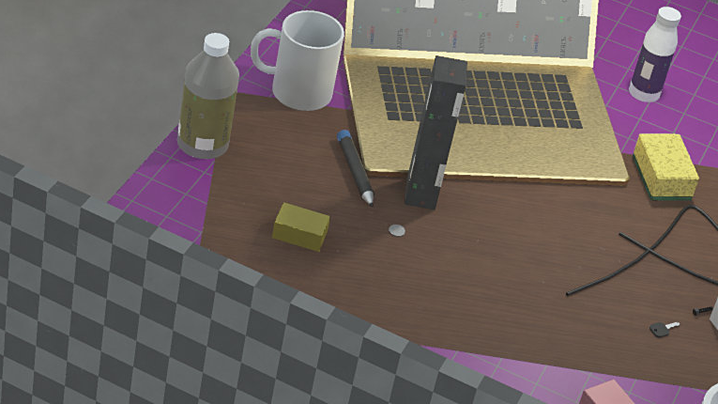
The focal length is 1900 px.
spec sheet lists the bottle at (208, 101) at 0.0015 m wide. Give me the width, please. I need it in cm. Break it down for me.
0.0015 m can't be right, so I'll go by the picture.
Depth: about 233.6 cm
Opposite edges: (183, 92), (234, 99)
Span in the image = sqrt((234 - 183)^2 + (99 - 92)^2) = 51 px
Actual span = depth * span in the image / focal length = 233.6 * 51 / 1900 = 6.3 cm
